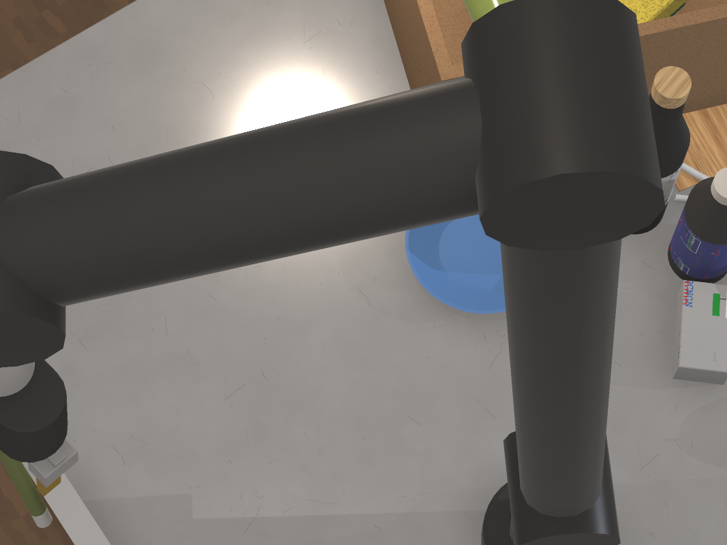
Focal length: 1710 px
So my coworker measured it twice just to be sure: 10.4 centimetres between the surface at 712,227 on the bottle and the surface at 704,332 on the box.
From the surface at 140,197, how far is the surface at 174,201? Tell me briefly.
It comes to 1.9 centimetres.
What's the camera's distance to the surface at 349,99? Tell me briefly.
163.5 centimetres from the camera.
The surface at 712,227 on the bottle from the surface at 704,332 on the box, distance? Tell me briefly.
You said it's 10.4 centimetres.
